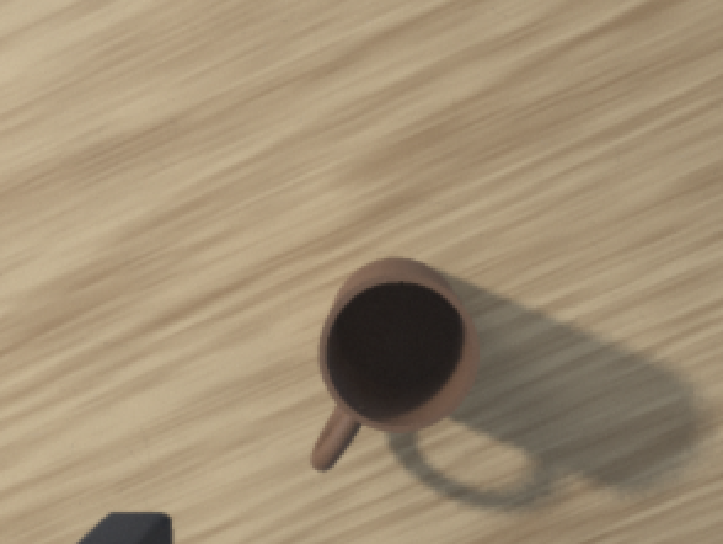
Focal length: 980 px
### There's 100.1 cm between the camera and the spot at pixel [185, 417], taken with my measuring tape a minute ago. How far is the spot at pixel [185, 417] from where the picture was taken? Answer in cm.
100.1 cm

